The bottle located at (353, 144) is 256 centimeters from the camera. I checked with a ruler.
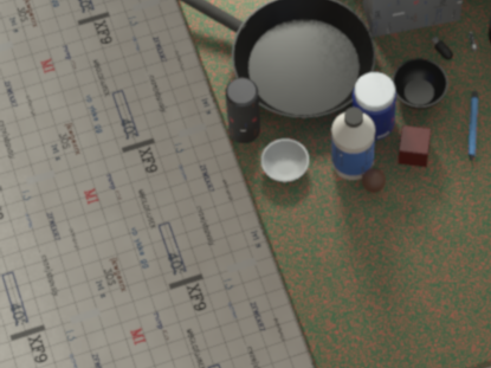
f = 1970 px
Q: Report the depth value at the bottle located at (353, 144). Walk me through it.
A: Depth ≈ 256.0 cm (given)
No estimate is needed, so the answer is 256.0 cm.
